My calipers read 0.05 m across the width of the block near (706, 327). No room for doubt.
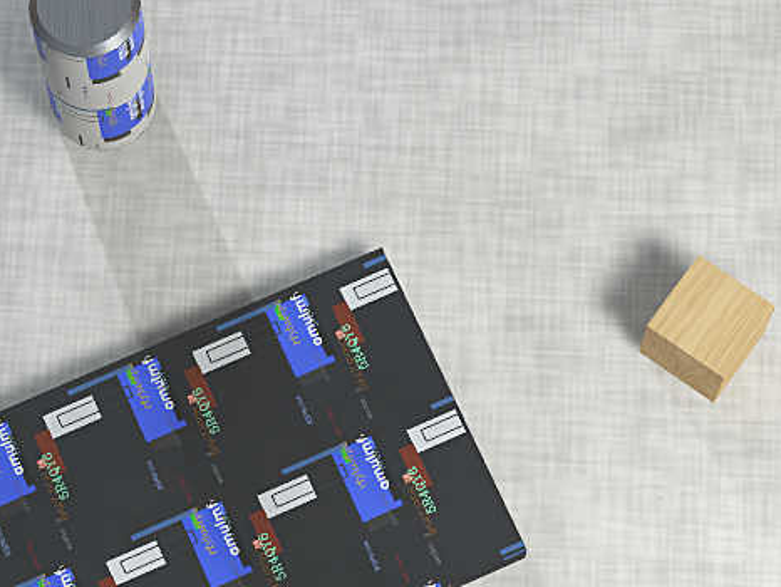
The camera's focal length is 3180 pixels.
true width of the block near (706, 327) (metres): 0.05
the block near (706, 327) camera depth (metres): 1.62
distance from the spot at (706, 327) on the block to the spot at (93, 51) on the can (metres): 0.34
